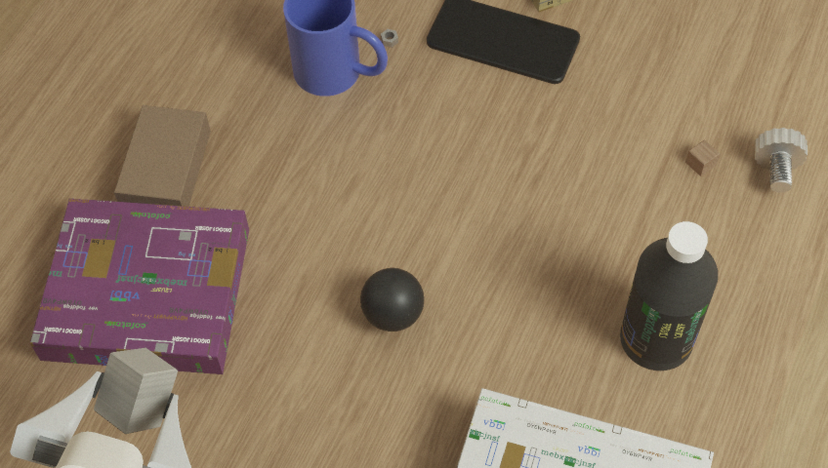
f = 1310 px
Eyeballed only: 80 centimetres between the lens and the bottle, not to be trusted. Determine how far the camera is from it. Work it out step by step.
True size ≈ 6.2 cm
Opposite edges: (633, 283), (707, 308)
Size in the image = √((707 − 633)² + (308 − 283)²) = 78 px
Distance = focal length × true size ÷ size in the image = 1310 × 6.2 ÷ 78 = 104.1 cm
